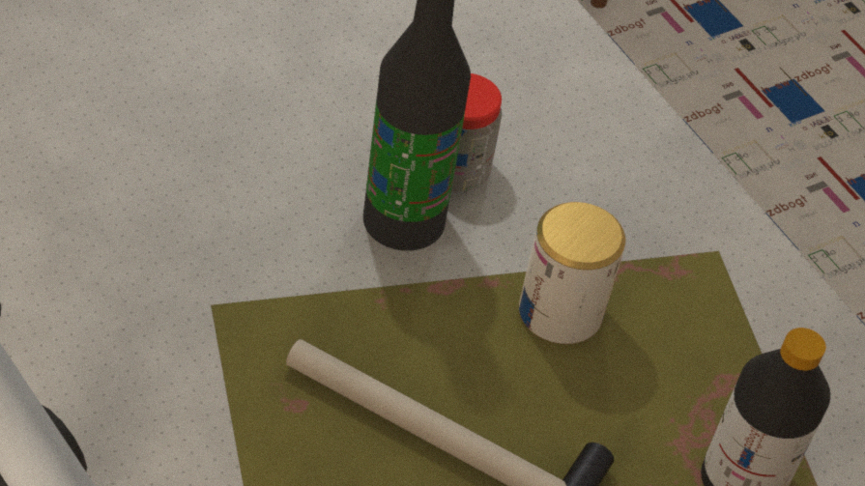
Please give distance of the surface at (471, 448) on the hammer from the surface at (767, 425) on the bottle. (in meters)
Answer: Just about 0.23 m.
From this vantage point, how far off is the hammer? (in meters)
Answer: I'd estimate 1.39 m.
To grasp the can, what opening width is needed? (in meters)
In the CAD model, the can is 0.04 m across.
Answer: I'll go with the given 0.04 m.
